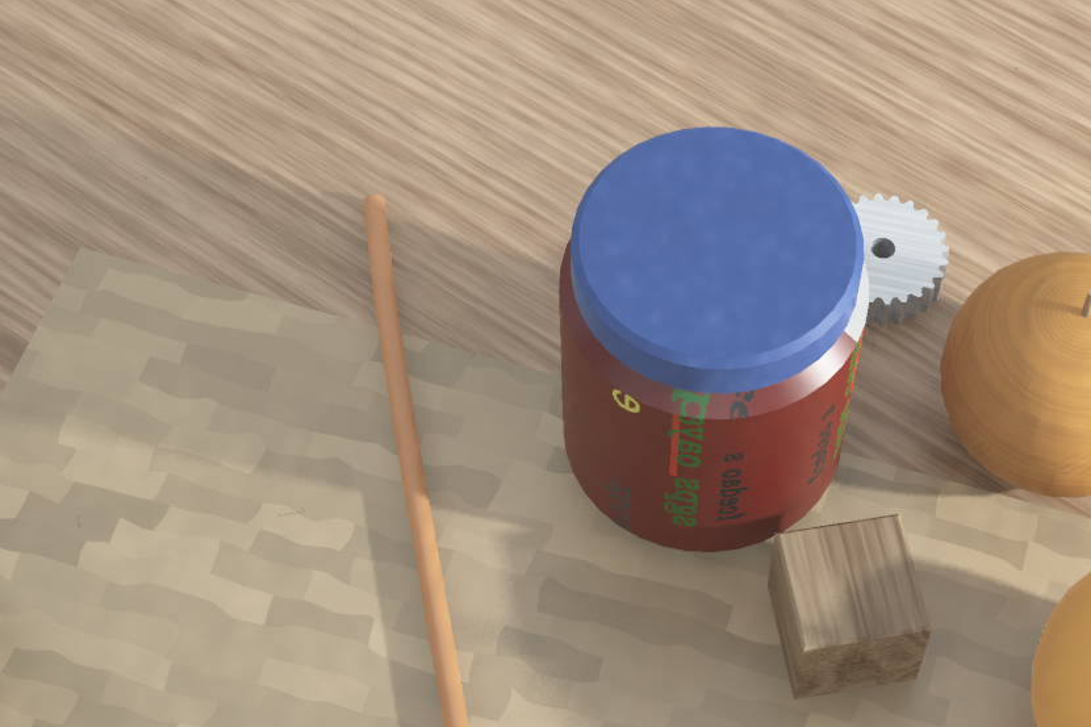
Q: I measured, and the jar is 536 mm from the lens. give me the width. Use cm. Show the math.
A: Depth = 53.6 cm (as stated)
Endpoints: (560, 339), (861, 339)
Apparent size = 861 - 560 = 301 px
Focal length ≈ 2180 px
Actual size = depth * apparent size / focal length = 53.6 * 301 / 2180 = 7.4 cm
